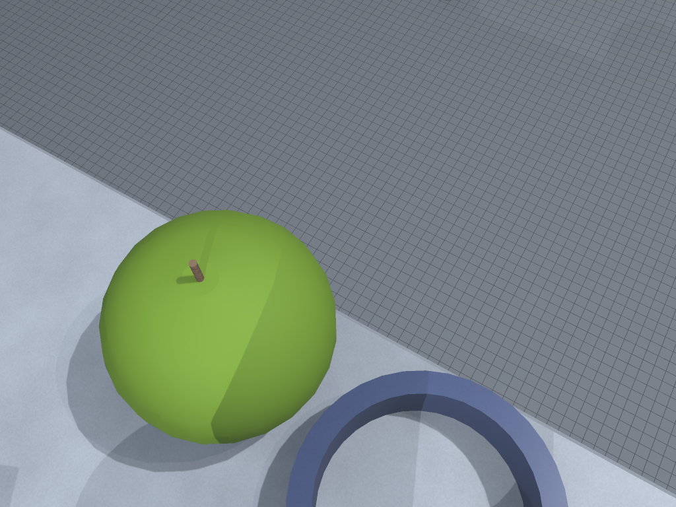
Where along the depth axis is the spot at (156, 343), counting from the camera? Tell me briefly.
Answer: Looks like 19.3 cm.
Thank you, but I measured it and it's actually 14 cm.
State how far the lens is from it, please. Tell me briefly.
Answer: According to the information above, 14 cm.
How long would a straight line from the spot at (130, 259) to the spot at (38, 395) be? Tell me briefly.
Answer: I get 6.4 cm.
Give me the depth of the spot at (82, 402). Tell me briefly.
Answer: The depth is 18.6 cm.
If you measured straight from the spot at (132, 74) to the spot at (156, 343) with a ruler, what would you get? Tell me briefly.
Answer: It comes to 78.8 cm.
